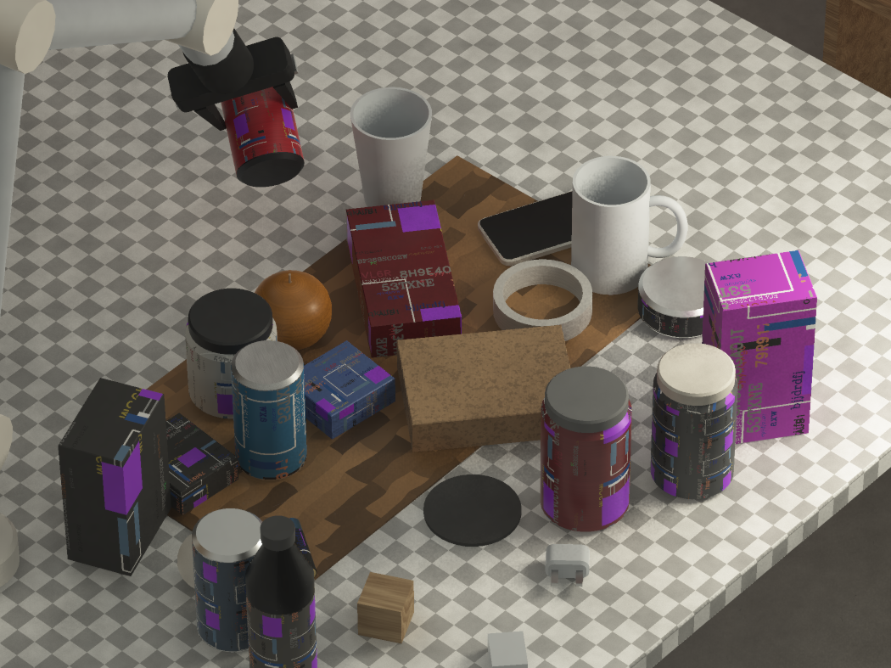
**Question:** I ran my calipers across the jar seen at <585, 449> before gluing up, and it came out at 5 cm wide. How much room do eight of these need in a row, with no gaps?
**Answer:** 40 cm

